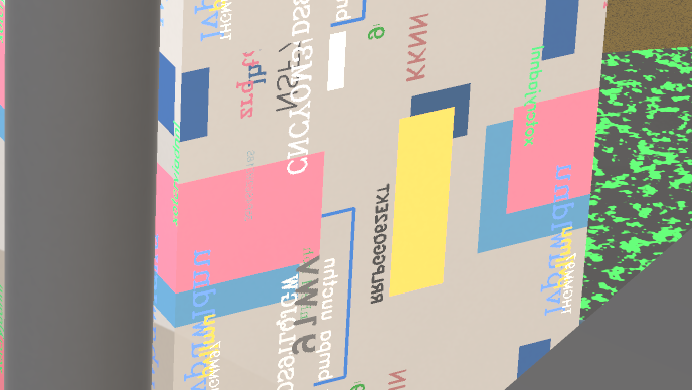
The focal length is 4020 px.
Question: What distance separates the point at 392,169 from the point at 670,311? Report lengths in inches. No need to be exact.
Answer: ~6 inches.

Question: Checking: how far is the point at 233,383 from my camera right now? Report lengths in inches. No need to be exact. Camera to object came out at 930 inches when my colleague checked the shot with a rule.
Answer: 930 inches can't be right. It looks like about 22 inches.

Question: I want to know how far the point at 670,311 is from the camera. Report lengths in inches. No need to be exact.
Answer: ~16 inches.

